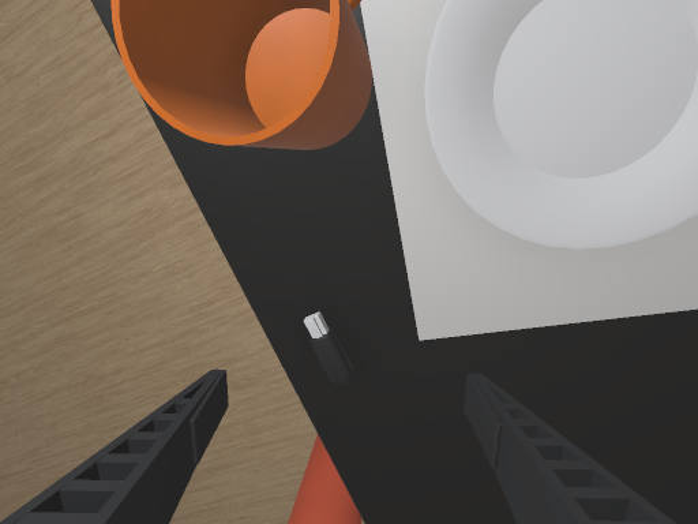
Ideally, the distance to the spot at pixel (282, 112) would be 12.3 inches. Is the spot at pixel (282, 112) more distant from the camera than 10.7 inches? No.
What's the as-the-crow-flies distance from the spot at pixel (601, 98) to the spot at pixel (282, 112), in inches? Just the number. 7.1
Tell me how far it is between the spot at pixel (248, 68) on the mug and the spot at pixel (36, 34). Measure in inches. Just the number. 55.2
